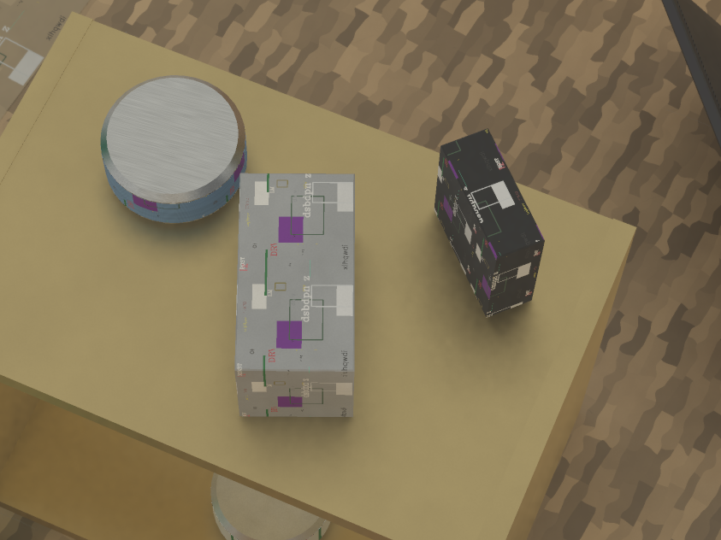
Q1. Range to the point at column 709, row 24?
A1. 151.2 centimeters.

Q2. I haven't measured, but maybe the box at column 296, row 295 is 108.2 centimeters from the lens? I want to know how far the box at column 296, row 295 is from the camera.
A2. 112.7 centimeters.

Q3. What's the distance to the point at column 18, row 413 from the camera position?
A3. 144.6 centimeters.

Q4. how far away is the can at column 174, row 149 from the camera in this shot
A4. 120.4 centimeters.

